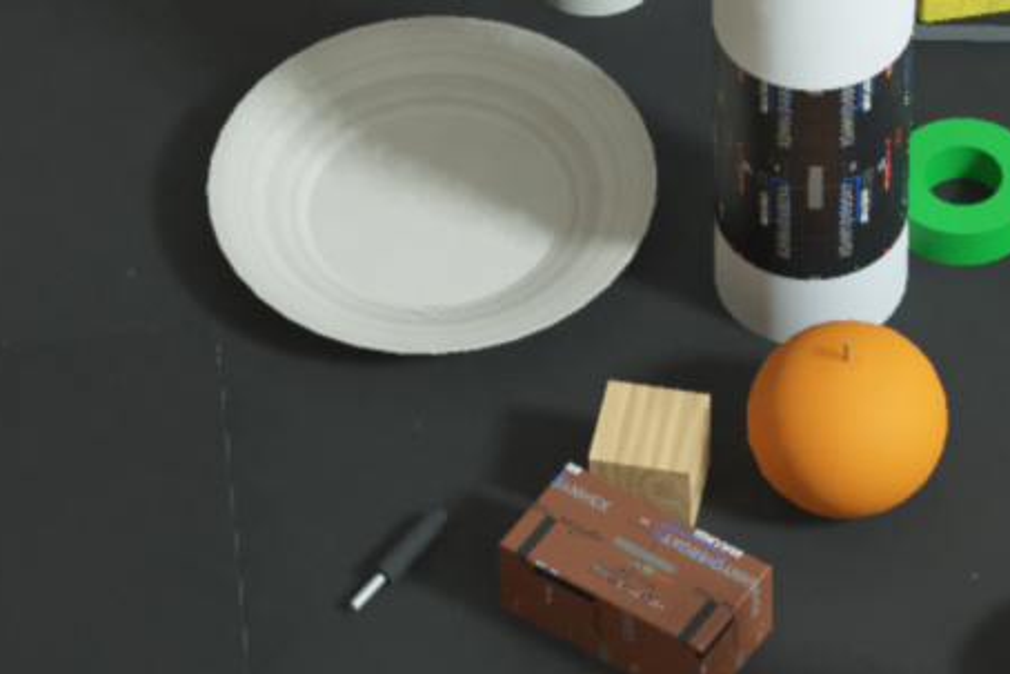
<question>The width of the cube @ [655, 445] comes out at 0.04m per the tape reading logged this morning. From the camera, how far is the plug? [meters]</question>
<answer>About 2.1m</answer>
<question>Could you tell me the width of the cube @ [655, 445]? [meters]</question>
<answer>0.04m</answer>
